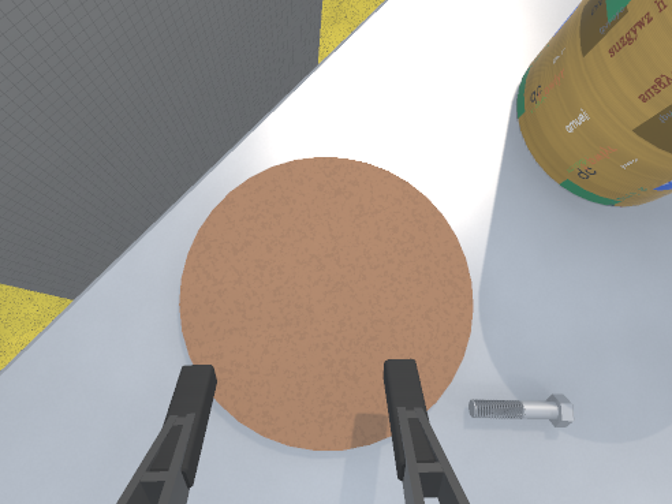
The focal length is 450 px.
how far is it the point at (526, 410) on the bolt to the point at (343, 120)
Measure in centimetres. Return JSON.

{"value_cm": 12.2}

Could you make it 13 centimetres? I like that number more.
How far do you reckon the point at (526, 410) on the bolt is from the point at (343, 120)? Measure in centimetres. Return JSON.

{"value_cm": 12.2}

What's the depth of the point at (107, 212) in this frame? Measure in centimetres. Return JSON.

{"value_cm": 76}

